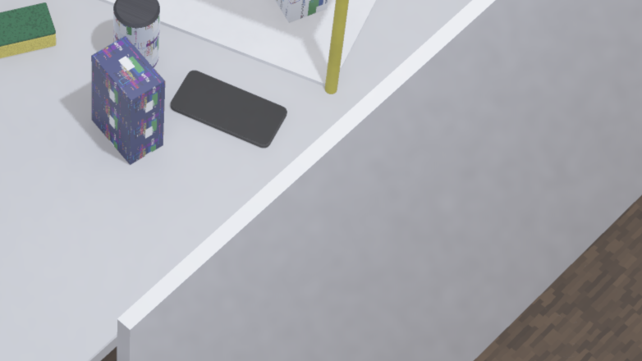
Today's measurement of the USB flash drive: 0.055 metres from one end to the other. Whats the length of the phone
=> 0.15 metres
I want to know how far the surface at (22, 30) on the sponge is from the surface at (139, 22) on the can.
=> 0.19 metres
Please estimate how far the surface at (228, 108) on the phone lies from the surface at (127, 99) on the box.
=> 0.22 metres
